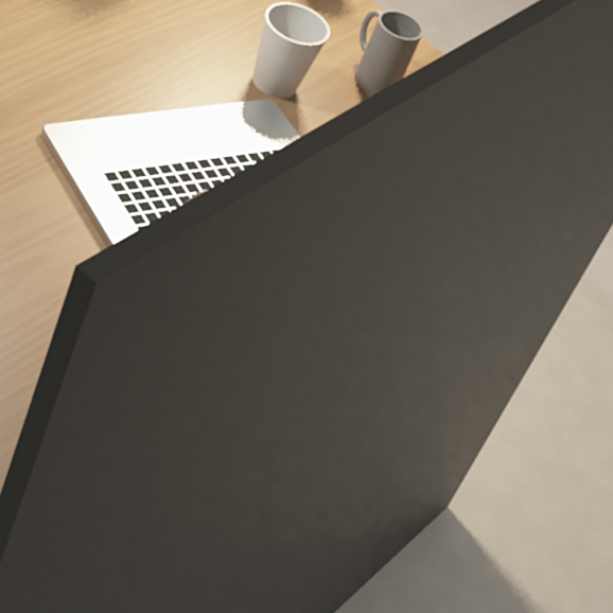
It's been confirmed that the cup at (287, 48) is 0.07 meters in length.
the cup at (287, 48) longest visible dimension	0.07 meters.
